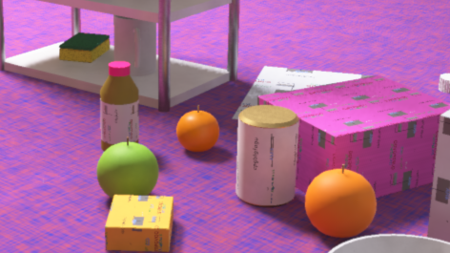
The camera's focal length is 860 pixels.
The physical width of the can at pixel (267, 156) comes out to 2.8 in.
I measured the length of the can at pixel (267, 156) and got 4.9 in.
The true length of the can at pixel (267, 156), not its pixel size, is 4.9 in.
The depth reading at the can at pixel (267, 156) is 41 in.
